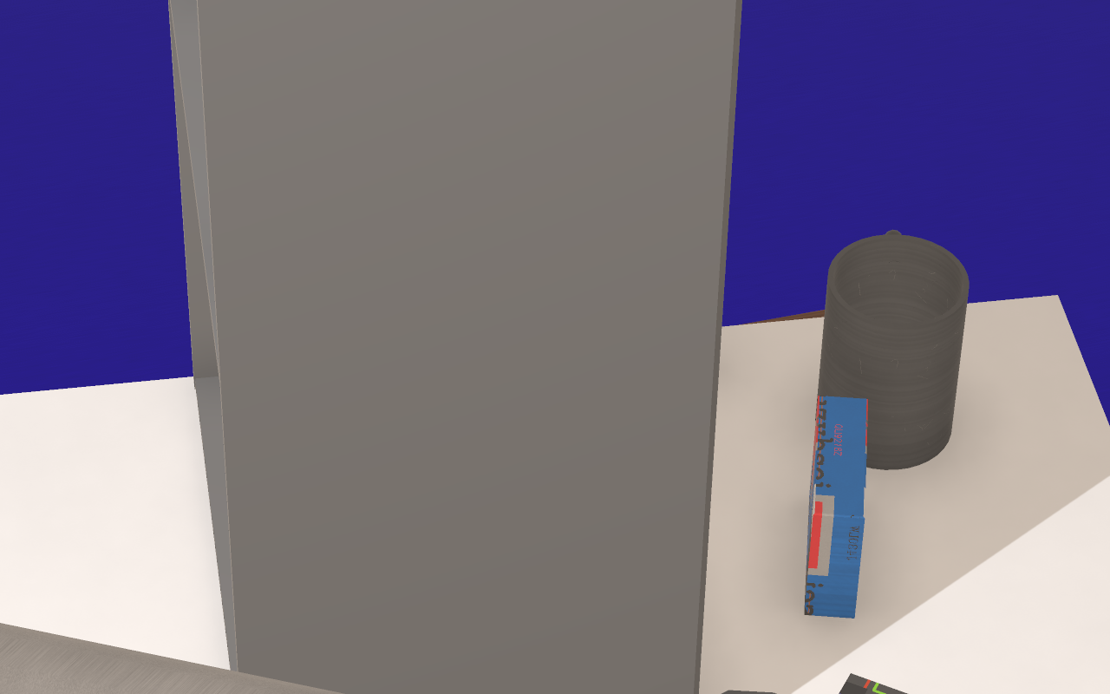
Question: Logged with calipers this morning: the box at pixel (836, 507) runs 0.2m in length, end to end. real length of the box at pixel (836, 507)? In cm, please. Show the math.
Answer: True size = 20.0 cm, as given
So the length is 20.0 cm.
